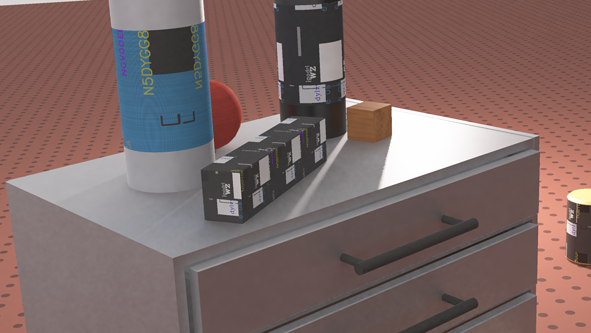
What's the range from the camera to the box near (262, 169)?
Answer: 85.8 centimeters
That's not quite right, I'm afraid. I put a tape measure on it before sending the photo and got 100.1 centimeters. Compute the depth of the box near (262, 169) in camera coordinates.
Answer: 100.1 centimeters
